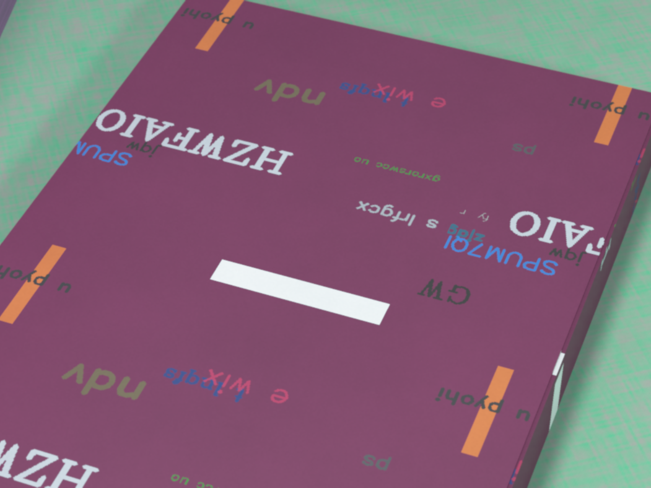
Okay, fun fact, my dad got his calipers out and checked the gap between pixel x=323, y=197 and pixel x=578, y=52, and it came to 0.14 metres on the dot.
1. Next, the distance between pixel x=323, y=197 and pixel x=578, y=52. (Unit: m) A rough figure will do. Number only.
0.14
